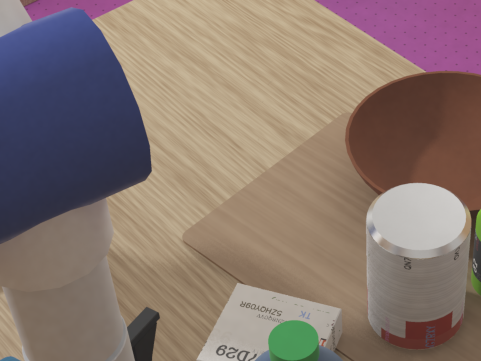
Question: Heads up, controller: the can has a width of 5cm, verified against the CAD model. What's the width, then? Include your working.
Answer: Real size ≈ 5.0 cm (from the question)
There's nothing to calculate: the width is 5.0 cm.
